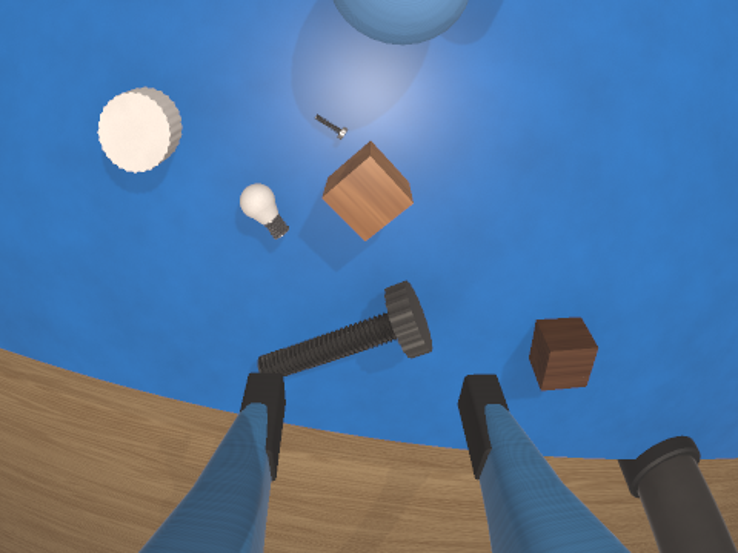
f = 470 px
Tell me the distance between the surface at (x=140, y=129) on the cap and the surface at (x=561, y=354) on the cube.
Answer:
29.9 cm
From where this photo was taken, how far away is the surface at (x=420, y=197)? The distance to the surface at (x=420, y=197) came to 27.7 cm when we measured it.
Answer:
27.7 cm
